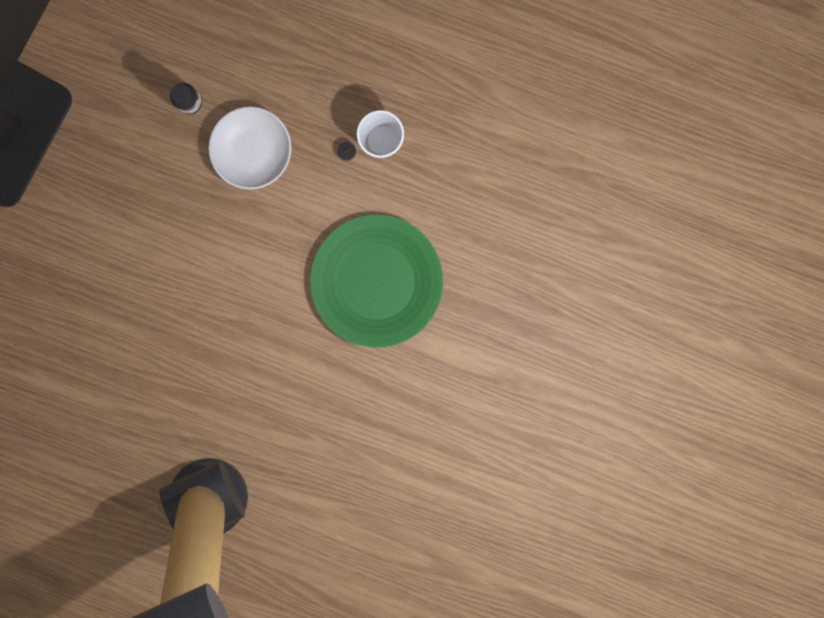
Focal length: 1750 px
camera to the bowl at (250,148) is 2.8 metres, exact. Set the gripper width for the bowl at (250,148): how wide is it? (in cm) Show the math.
Depth = 280.0 cm, as given
Edge pixels: (221, 119), (278, 176)
Size in the image = sqrt((278 - 221)^2 + (176 - 119)^2) = 81 px
True size = depth * size in the image / focal length = 280.0 * 81 / 1750 = 13.0 cm
